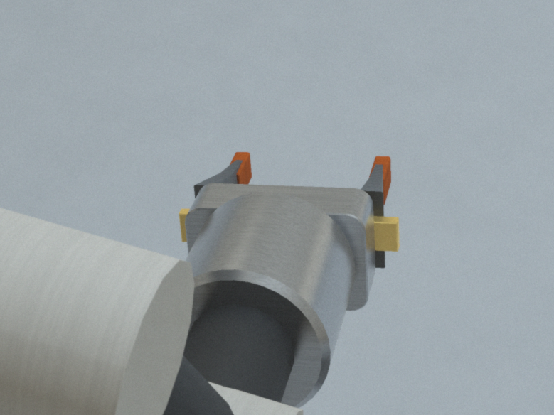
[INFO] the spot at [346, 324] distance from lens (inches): 43
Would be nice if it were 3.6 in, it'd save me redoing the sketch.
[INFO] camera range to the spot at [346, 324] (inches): 43
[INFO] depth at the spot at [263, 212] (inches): 22.9
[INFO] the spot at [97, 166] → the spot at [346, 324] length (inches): 10.4
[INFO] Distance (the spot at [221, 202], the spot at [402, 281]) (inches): 20.8
